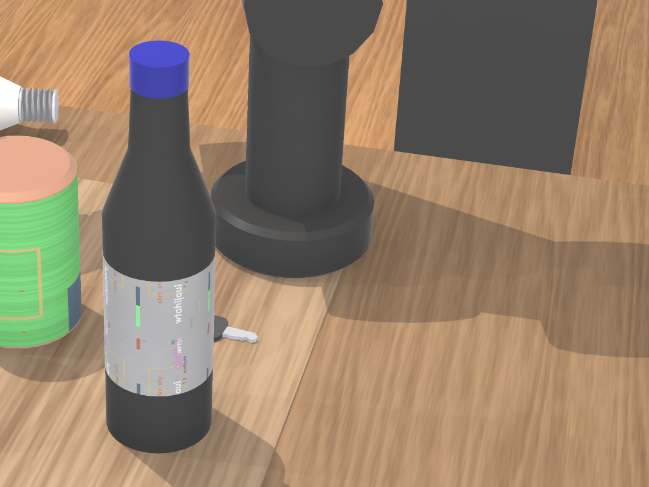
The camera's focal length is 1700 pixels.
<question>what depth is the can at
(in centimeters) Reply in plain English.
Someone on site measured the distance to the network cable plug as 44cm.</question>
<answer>The can is at a depth of 97.4 cm.</answer>
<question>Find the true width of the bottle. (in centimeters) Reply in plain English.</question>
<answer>The width of the bottle is 5.9 cm.</answer>
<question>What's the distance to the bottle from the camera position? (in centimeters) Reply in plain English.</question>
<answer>Along the camera's viewing axis, the bottle is 87.6 cm out.</answer>
